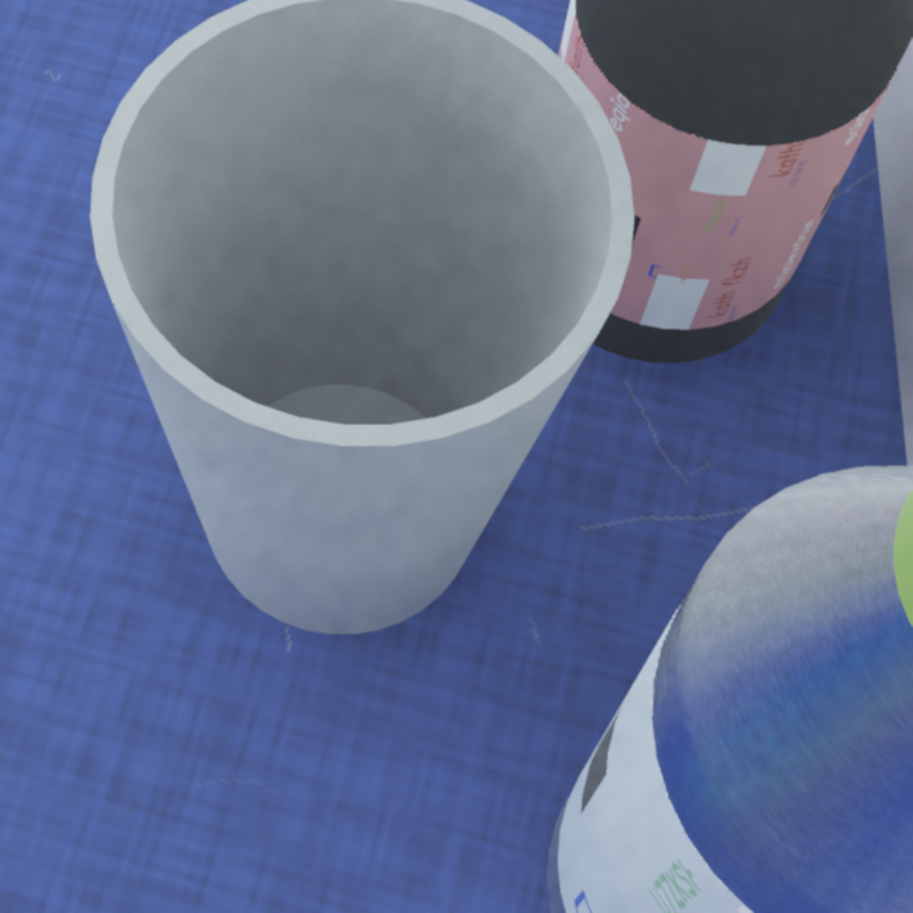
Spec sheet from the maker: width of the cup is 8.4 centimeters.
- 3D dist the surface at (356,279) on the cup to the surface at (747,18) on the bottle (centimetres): 10
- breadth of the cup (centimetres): 8.4
